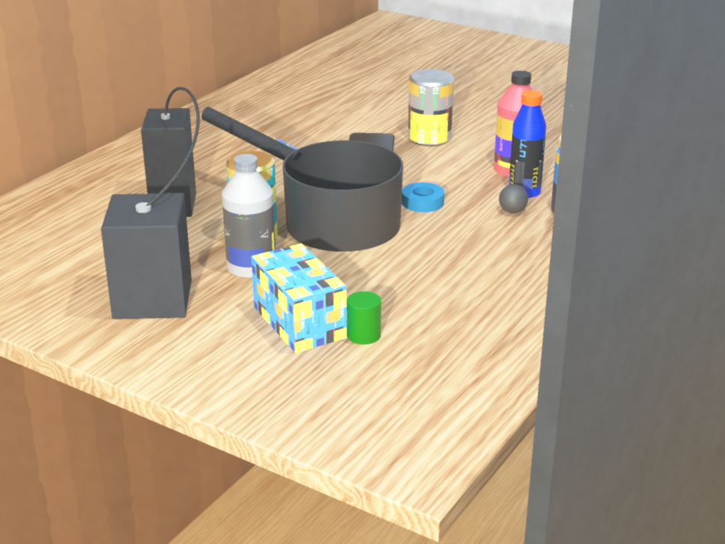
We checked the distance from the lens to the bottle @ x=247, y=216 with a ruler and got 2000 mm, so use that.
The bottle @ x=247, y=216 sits 2000 mm from the camera.
